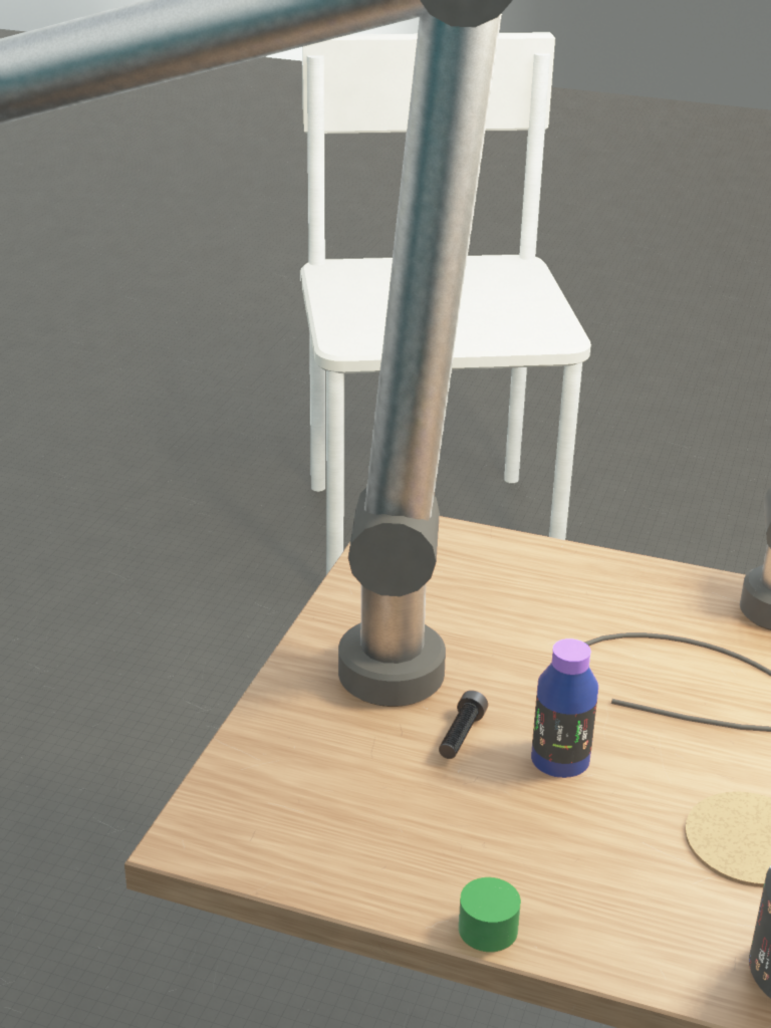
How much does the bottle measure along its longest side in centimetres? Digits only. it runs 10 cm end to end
10
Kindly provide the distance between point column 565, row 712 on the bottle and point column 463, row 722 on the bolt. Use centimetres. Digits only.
8.7
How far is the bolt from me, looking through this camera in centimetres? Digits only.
103.4
